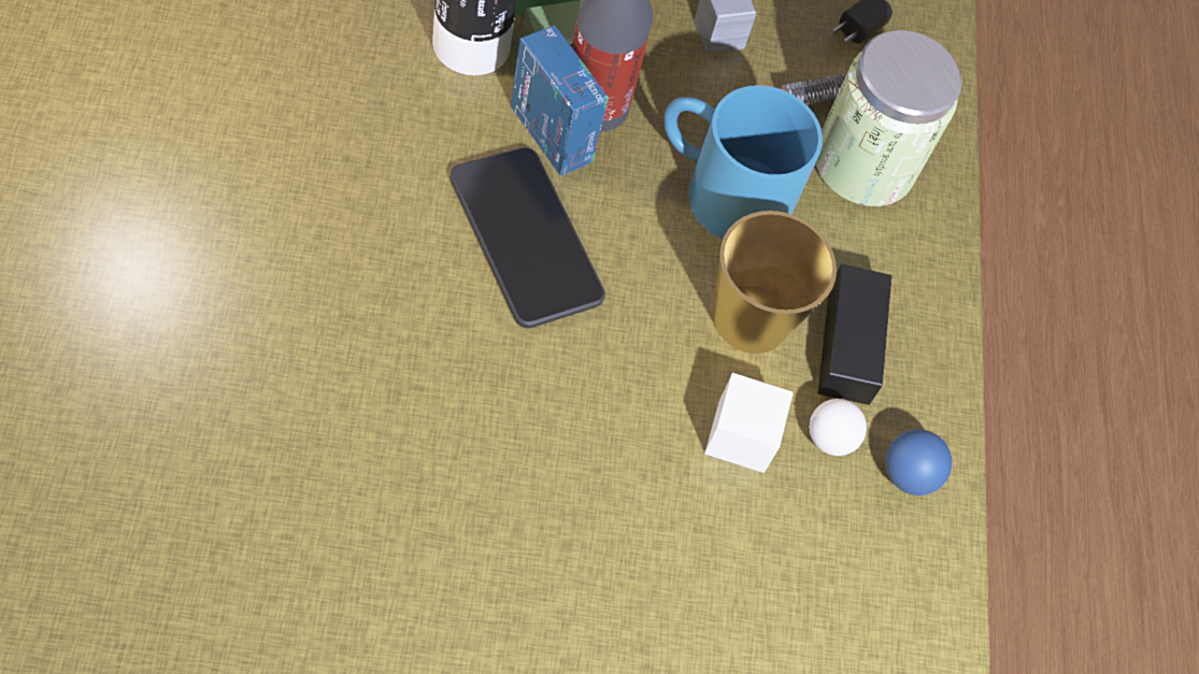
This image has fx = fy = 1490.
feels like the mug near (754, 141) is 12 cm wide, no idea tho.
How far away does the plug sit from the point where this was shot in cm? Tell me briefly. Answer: Approximately 122 cm.
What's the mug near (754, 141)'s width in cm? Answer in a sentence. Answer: My estimate is 9.7 cm.
